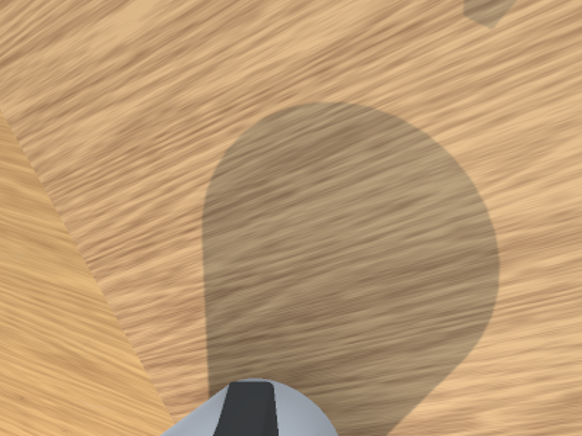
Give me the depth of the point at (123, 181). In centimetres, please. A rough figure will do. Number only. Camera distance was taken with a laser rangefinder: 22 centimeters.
22
